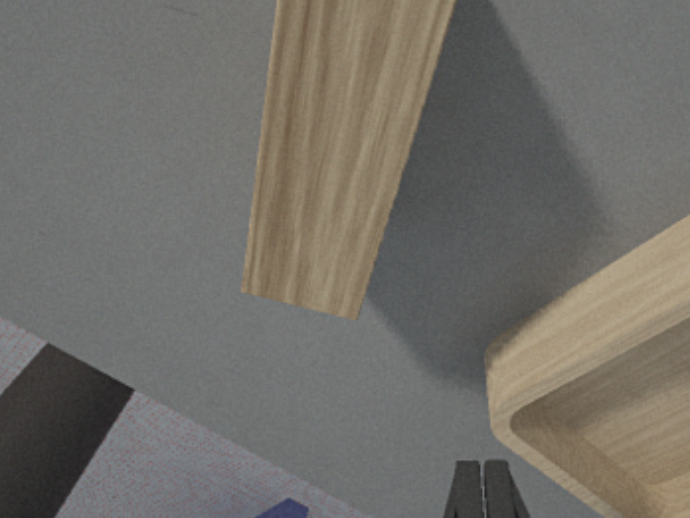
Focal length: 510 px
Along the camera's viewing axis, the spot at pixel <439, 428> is 24.2 centimeters out.
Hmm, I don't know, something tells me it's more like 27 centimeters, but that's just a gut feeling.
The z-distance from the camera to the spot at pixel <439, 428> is 24.2 centimeters.
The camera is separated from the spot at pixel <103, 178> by 19 centimeters.
